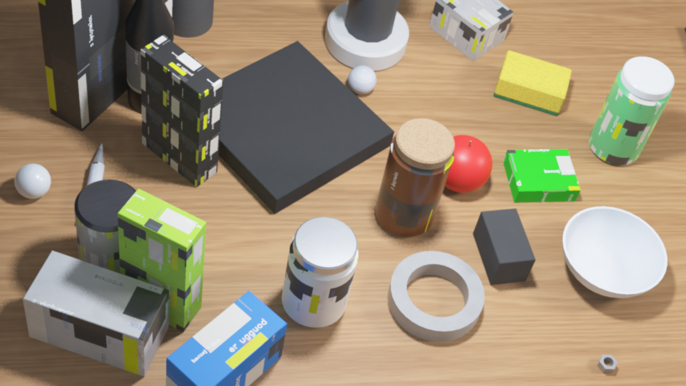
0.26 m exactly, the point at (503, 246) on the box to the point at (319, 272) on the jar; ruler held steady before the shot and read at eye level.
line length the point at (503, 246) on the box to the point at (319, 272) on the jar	0.26 m
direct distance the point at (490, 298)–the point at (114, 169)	0.49 m
